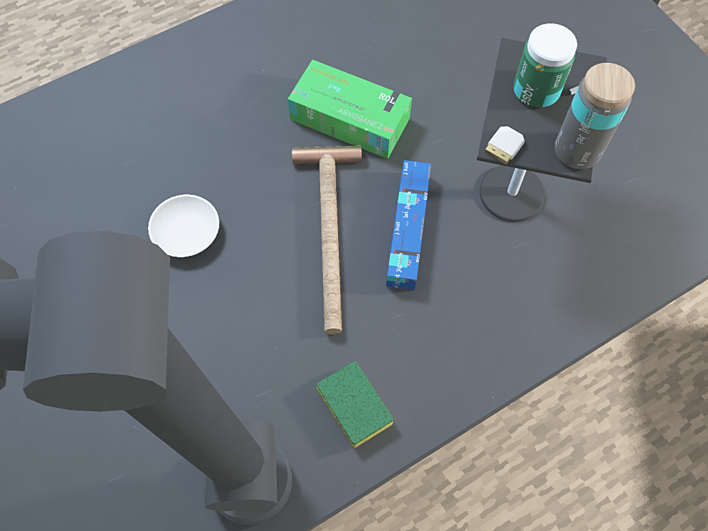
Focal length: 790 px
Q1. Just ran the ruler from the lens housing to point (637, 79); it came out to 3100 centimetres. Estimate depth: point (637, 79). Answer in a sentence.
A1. That 3100 centimetres doesn't fit this picture. I'd estimate 135 centimetres.

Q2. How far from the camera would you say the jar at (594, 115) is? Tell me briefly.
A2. Depth: 89 centimetres.

